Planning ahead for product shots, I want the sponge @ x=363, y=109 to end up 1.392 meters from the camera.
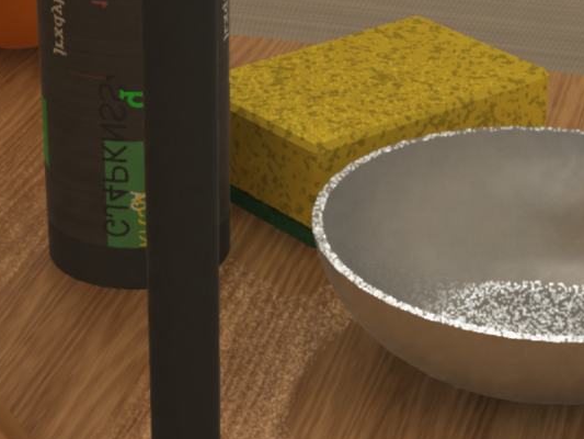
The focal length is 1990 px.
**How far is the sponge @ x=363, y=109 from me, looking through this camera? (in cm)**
67 cm.

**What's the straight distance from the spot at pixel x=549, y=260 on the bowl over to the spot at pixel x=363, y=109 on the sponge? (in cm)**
8.4 cm.

